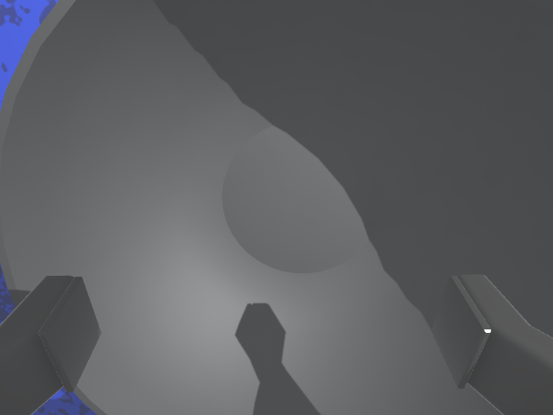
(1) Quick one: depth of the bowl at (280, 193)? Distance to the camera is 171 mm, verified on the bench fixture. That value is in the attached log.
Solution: 171 mm
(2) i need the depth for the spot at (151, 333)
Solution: About 159 mm
